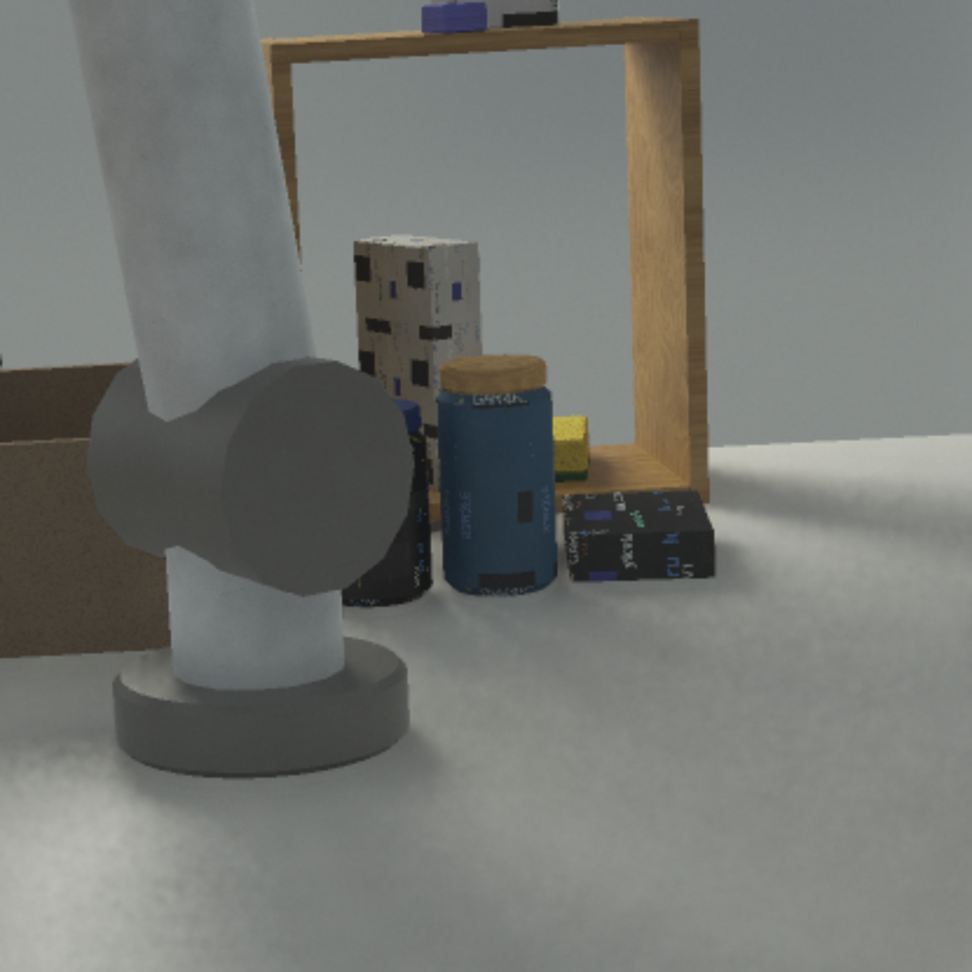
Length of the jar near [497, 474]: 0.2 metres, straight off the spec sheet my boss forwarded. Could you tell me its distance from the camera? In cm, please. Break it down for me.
Actual span ≈ 20.0 cm (your figure)
Opposite edges: (492, 354), (501, 595)
Span in the image = √((501 − 492)² + (595 − 354)²) = 241 px
Focal length ≈ 2610 px
Distance from the camera = focal length × actual span ÷ span in the image = 2610 × 20.0 ÷ 241 = 216.6 cm
